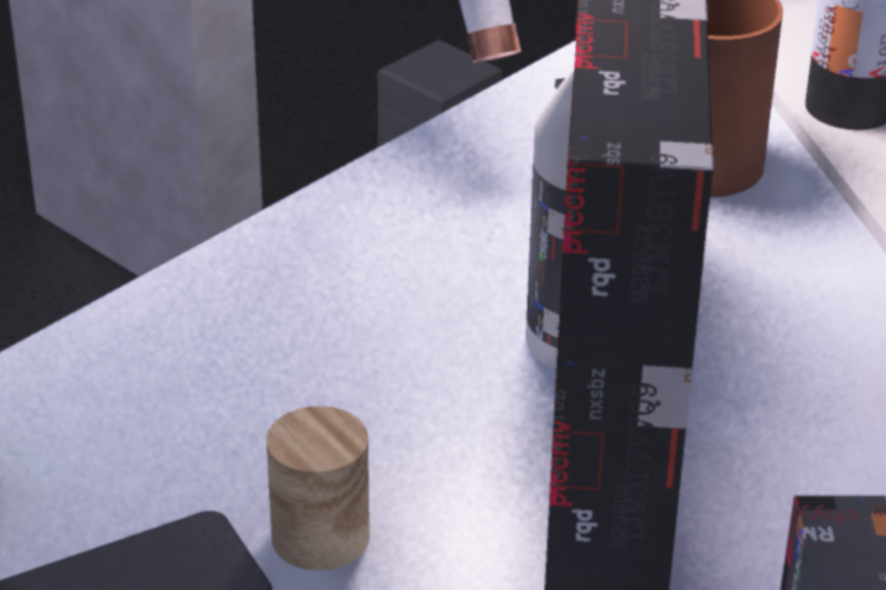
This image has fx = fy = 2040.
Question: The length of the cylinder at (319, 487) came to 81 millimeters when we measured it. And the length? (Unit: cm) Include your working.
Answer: True span ≈ 8.1 cm, as given
No estimate is needed, so the answer is 8.1 cm.
